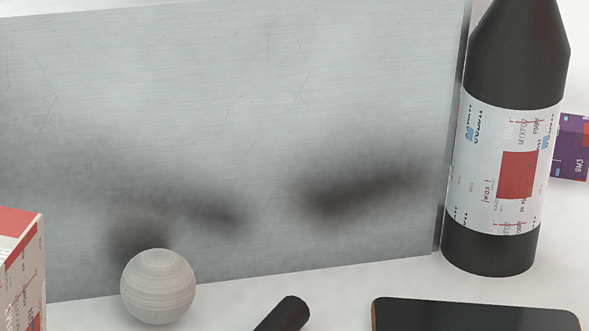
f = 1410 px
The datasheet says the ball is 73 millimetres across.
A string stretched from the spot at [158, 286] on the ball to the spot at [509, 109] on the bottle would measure 388 millimetres.
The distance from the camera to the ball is 1354 millimetres.
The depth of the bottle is 1388 millimetres.
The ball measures 73 millimetres across.
